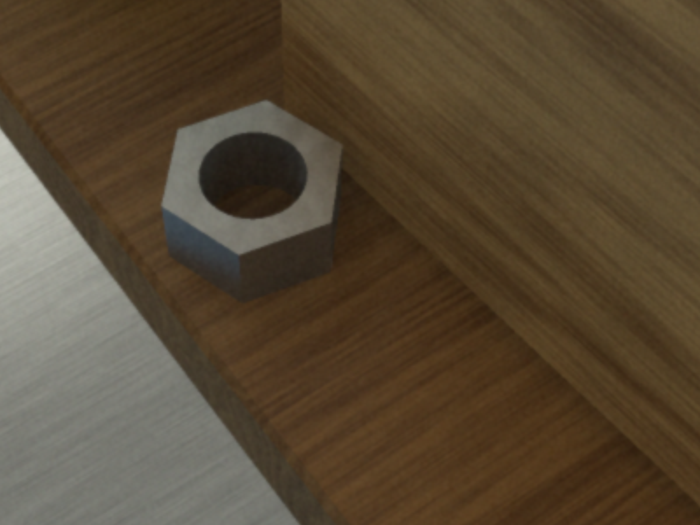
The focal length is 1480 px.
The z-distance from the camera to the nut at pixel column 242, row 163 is 353 mm.
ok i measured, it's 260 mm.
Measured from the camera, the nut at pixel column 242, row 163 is 260 mm away.
